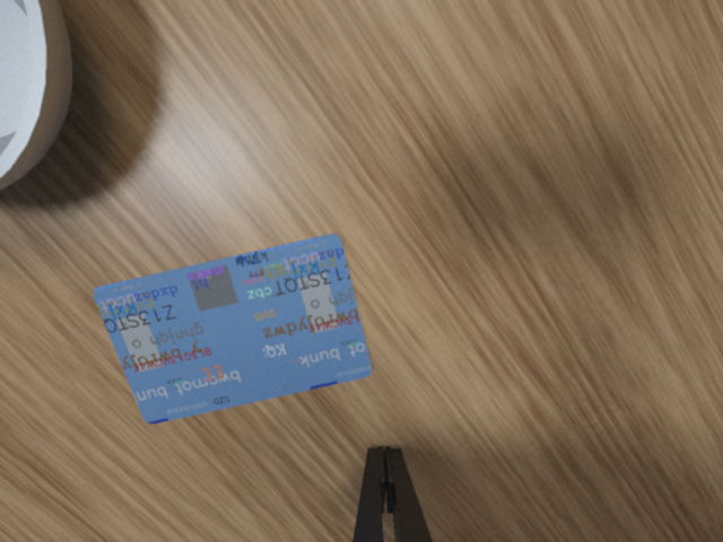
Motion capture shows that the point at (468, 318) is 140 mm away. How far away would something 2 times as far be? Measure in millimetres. 280
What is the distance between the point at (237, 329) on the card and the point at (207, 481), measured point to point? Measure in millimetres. 67
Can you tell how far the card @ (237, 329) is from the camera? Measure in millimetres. 137
